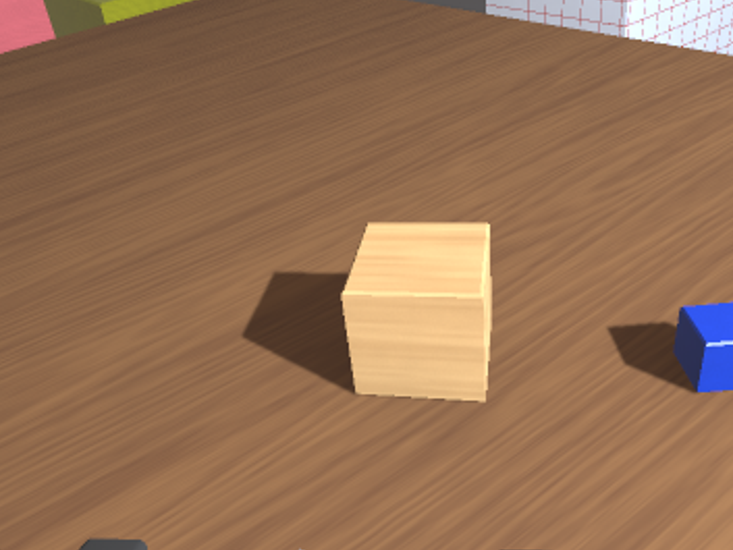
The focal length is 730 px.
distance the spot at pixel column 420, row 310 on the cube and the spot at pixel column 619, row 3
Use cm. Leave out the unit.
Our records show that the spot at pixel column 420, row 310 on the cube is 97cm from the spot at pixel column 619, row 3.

97

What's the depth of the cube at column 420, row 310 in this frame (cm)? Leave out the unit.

26.1

